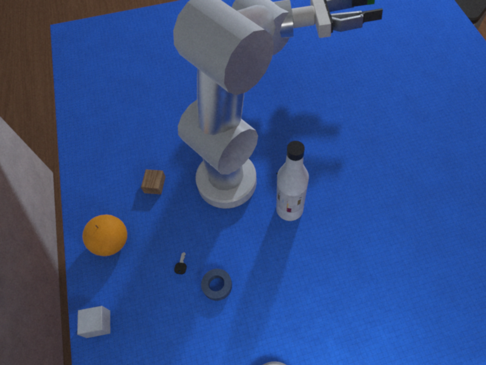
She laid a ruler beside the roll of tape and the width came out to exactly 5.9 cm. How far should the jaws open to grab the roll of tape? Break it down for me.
Actual span = 5.9 cm, as given
There's nothing to calculate: the width is 5.9 cm.
